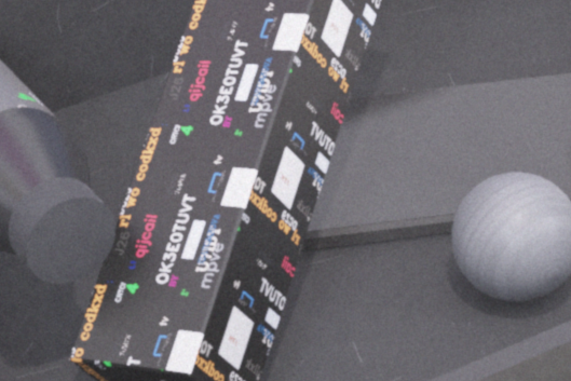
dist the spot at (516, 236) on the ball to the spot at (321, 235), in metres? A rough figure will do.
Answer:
0.08 metres.
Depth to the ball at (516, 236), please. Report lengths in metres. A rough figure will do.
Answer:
0.75 metres.
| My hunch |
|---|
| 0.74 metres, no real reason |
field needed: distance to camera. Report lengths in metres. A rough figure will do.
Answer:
0.75 metres.
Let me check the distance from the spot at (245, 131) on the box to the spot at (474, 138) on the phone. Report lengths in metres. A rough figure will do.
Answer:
0.14 metres.
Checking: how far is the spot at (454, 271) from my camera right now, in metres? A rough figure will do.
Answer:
0.79 metres.
